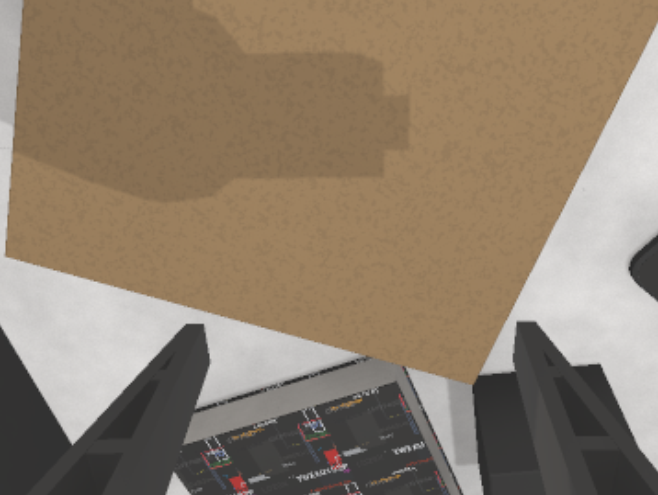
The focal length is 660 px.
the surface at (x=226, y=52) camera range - 253 millimetres
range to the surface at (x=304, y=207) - 280 millimetres
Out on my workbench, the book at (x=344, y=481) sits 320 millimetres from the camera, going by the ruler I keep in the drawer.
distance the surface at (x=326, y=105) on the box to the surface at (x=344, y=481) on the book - 183 millimetres
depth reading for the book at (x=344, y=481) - 320 millimetres
